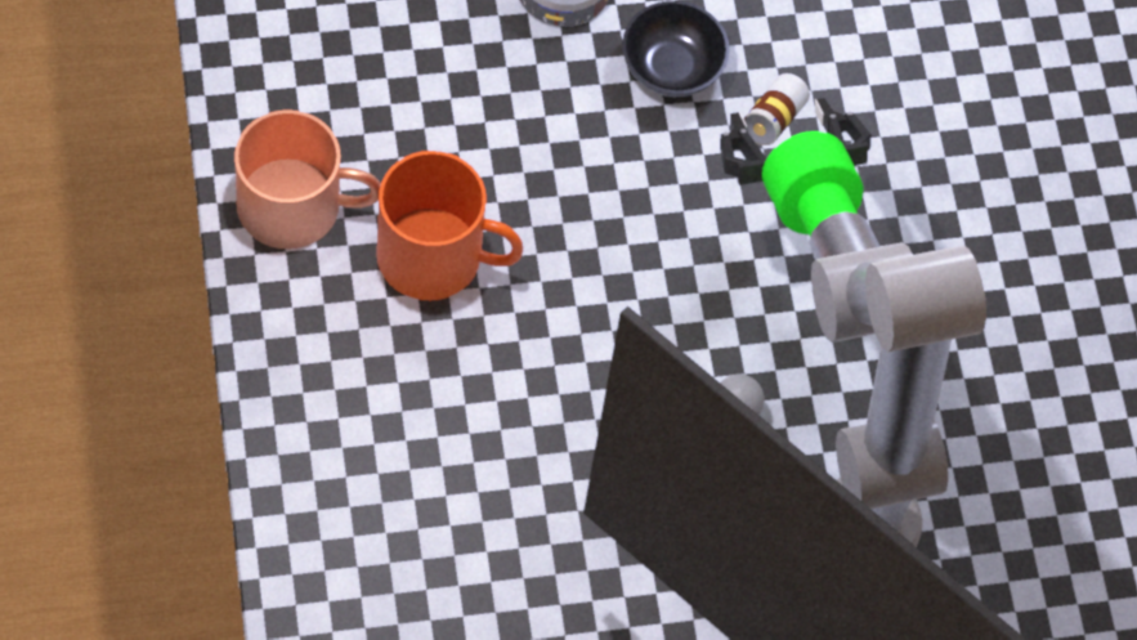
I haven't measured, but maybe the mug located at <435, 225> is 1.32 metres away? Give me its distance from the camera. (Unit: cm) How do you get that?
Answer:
Physical size ≈ 10.2 cm
Endpoints: (377, 252), (486, 196)
Size in the image = √((486 − 377)² + (252 − 196)²) = 123 px
Focal length ≈ 3440 px
Depth = focal length × physical size / size in the image = 3440 × 10.2 / 123 = 285.3 cm
